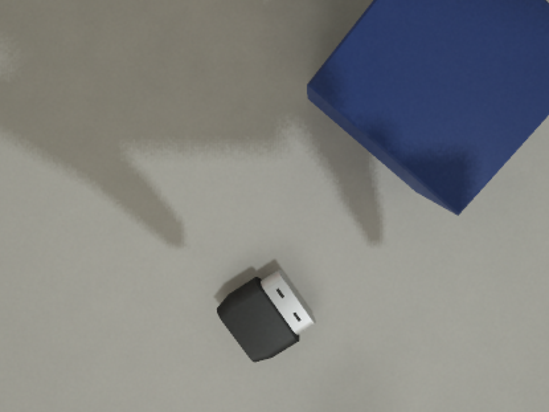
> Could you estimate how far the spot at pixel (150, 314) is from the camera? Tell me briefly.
Its depth is about 17 cm.
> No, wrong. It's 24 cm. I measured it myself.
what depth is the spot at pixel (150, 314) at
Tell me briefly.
24 cm from the camera.
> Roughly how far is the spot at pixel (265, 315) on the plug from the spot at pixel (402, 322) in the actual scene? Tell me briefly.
It comes to 7 cm.
